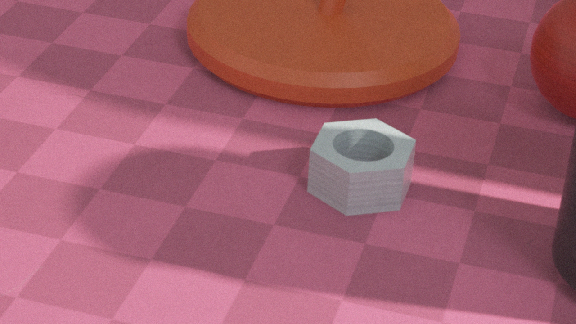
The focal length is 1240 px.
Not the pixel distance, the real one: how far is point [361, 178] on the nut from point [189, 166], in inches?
Roughly 3.1 inches
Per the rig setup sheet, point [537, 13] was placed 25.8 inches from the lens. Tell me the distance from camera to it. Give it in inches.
25.8 inches
